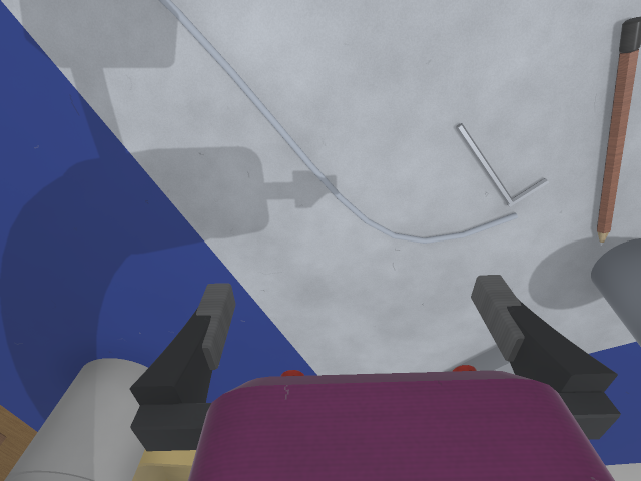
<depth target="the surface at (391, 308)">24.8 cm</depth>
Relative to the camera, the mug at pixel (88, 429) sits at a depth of 23.9 cm.
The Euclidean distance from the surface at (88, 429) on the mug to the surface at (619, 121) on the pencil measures 38.3 cm.
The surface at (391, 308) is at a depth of 24.8 cm.
